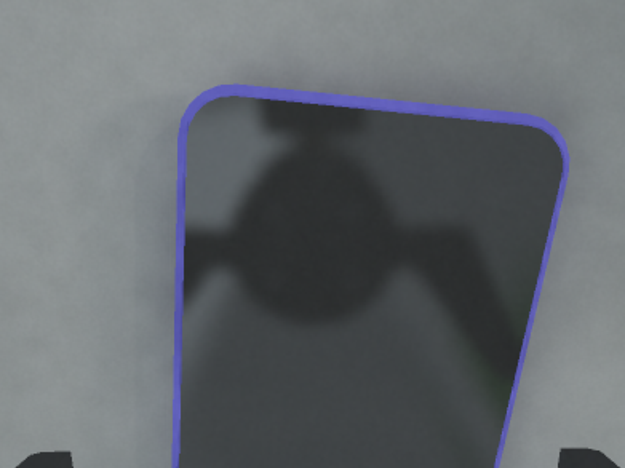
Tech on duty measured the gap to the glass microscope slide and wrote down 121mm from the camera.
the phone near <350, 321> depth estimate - 104mm.
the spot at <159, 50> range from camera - 99mm.
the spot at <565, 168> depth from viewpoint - 97mm.
